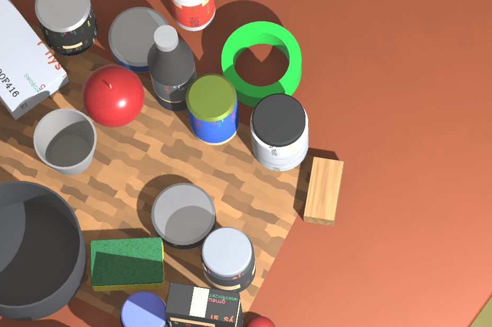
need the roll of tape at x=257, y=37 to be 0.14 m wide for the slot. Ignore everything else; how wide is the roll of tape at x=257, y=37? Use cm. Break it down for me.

Distance ≈ 312.2 cm
Opposite edges: (223, 73), (300, 50)
Size in the image = √((300 - 223)² + (73 - 50)²) = 80 px
Focal length ≈ 2340 px
Real size = distance · size in the image / focal length = 312.2 · 80 / 2340 = 10.7 cm
